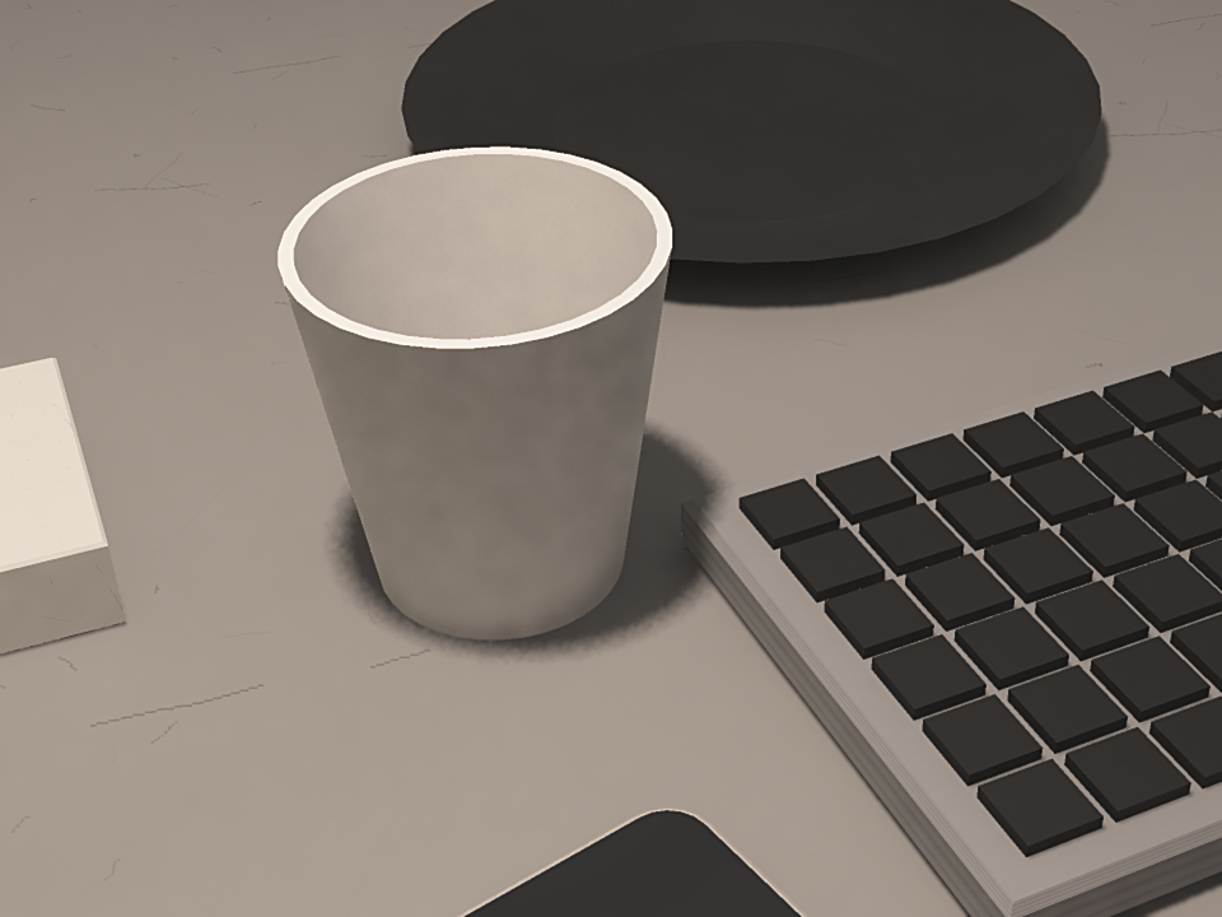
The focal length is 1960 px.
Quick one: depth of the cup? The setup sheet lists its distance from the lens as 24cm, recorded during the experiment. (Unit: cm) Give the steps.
Depth ≈ 24.0 cm (from the question)
So the depth is 24.0 cm.
